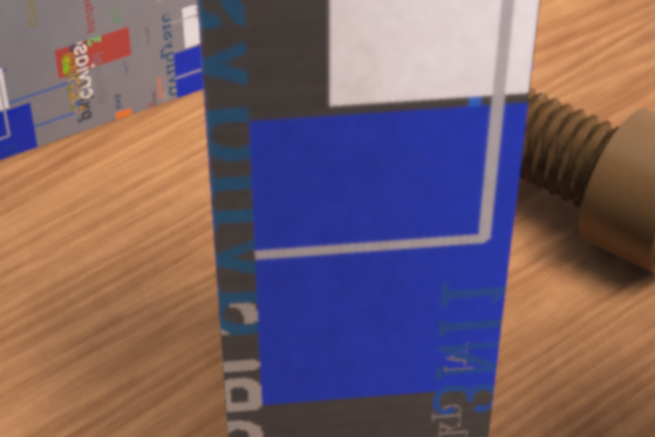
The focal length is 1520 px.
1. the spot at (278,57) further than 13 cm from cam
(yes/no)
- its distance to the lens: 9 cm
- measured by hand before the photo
no
